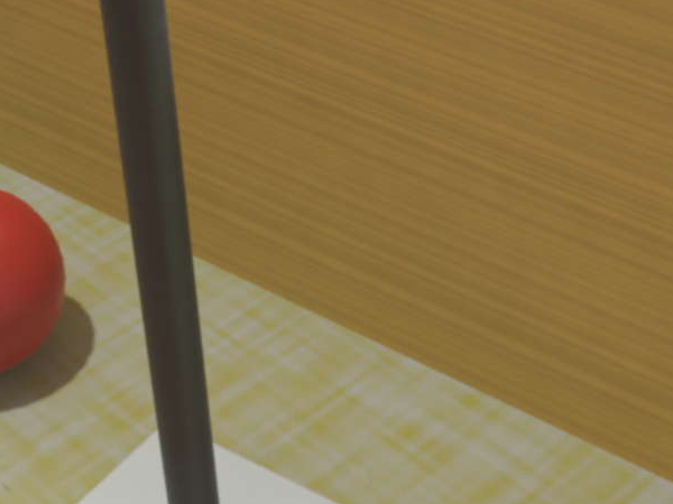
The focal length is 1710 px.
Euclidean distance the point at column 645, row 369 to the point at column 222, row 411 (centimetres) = 14.8
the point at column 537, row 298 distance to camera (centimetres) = 55.2
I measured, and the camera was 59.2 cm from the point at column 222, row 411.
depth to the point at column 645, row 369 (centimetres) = 53.8
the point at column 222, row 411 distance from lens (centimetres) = 59.2
